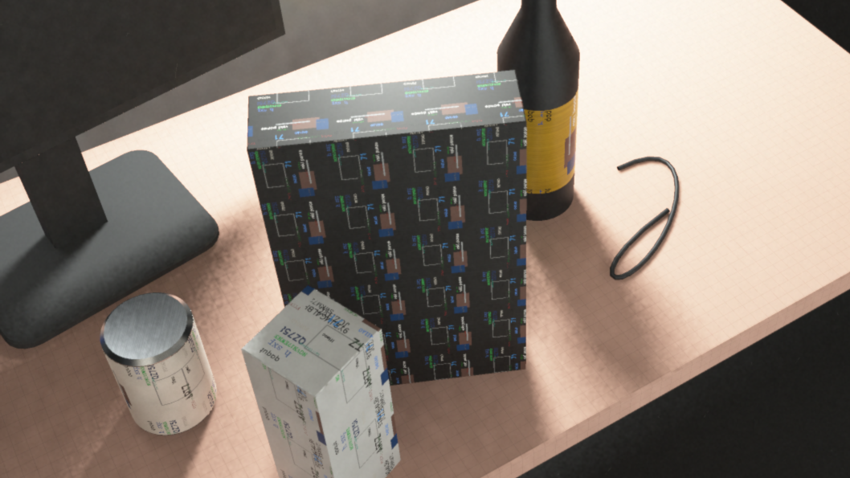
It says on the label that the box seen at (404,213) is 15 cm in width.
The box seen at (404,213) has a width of 15 cm.
